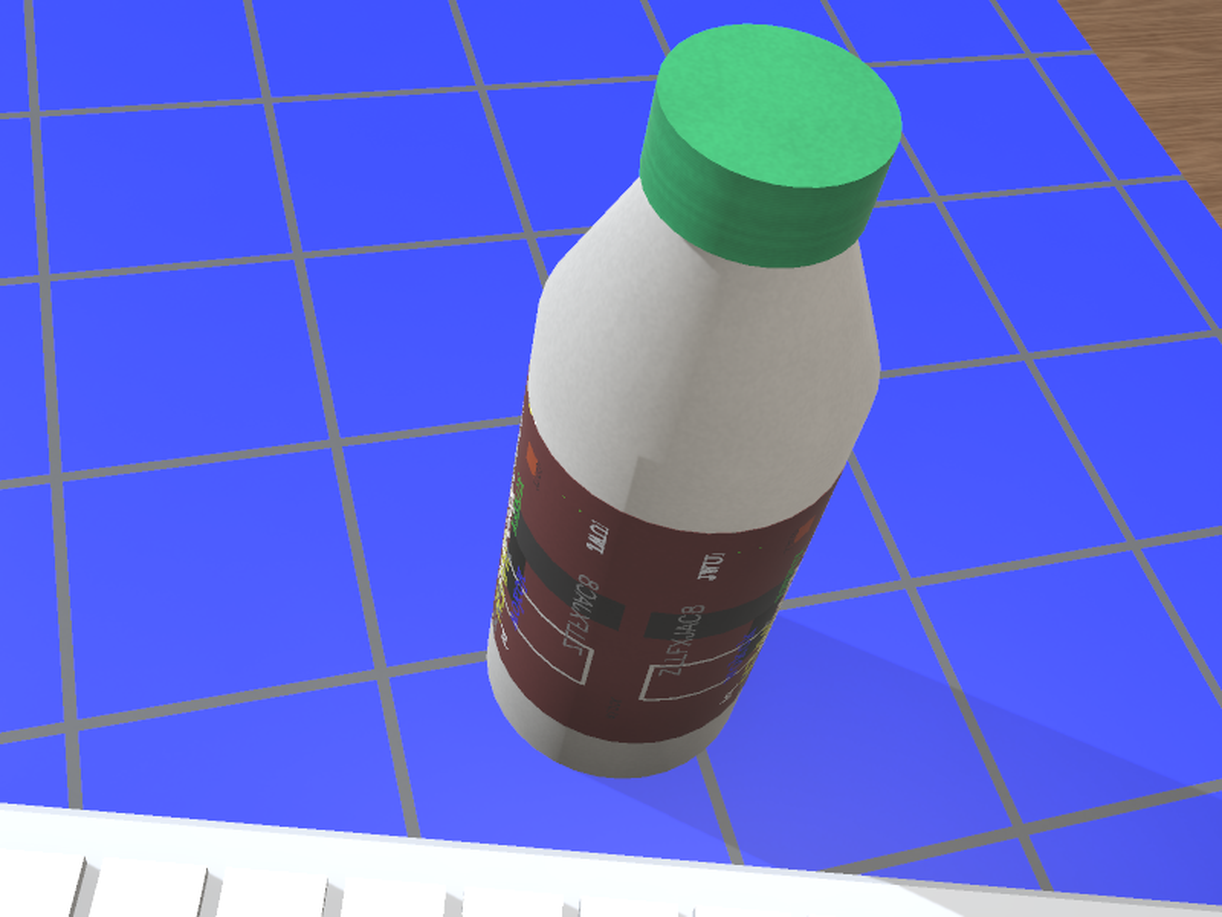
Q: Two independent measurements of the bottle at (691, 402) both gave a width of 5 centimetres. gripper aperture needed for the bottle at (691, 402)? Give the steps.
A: True span ≈ 5.0 cm (given)
So the width is 5.0 cm.
